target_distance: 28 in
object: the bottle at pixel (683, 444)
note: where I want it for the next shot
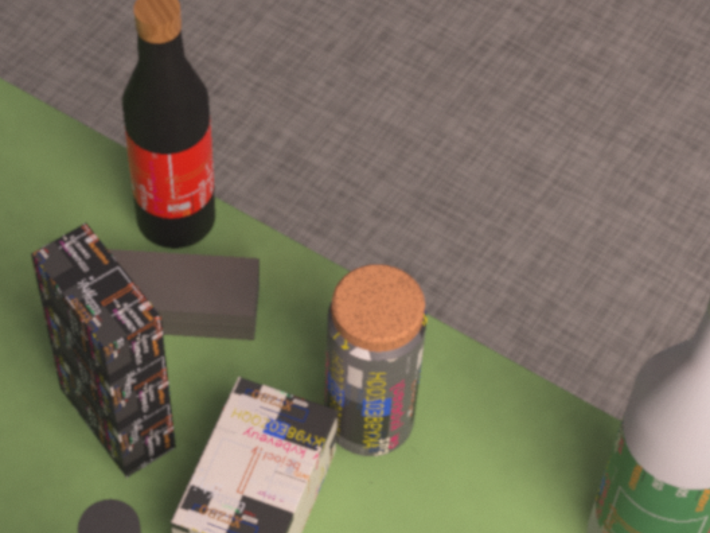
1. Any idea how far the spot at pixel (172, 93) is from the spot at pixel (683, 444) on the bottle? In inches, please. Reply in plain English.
It's about 16 in.
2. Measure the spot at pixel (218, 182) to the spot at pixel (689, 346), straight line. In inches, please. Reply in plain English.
approx 53.7 in
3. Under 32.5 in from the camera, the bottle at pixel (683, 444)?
No
